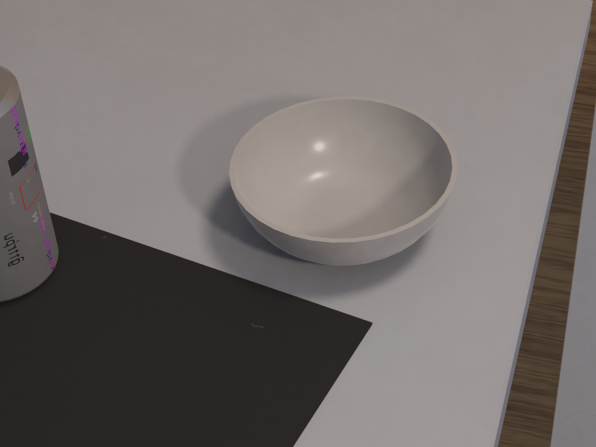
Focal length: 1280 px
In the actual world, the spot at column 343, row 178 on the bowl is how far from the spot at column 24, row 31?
~11.2 in
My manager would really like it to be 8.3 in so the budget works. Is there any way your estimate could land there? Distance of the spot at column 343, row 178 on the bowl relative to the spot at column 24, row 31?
~11.2 in
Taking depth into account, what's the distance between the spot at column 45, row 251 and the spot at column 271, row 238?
~4.9 in
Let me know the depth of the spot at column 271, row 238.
~26.8 in
